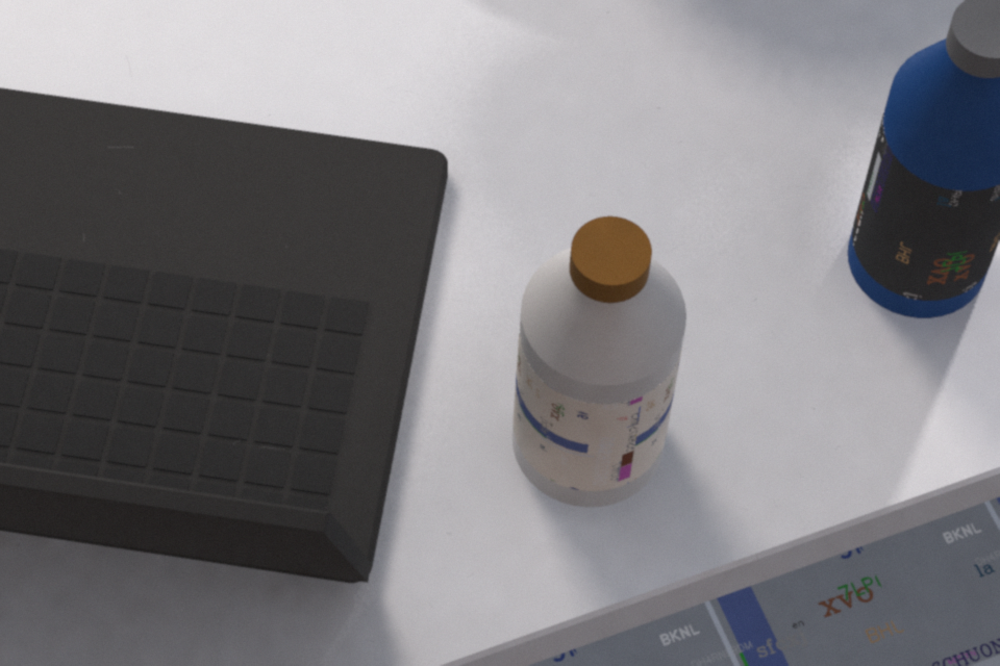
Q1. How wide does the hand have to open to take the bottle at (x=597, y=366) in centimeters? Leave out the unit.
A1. 6.2

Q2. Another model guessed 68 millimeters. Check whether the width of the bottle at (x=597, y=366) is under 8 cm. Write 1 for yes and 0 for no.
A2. 1

